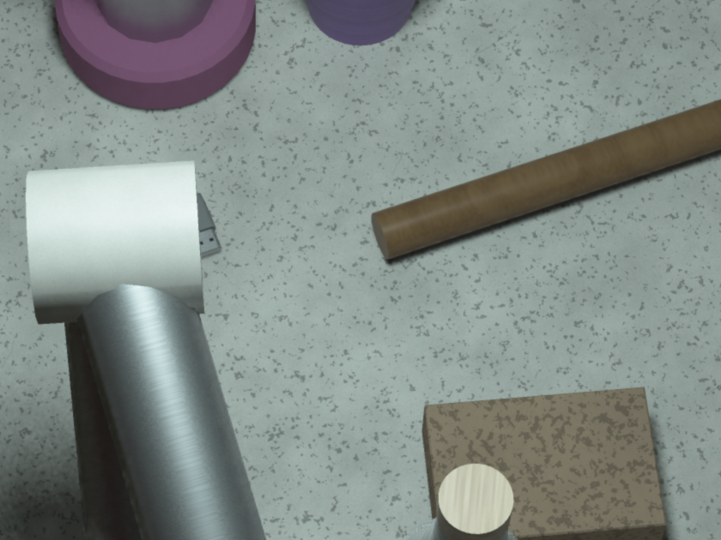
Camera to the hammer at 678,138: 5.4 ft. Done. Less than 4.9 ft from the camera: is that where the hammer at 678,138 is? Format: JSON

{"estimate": false}

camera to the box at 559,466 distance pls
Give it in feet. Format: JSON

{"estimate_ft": 5}

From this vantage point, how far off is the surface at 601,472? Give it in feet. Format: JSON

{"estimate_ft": 5}

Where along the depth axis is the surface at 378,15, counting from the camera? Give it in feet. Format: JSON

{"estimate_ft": 5.5}

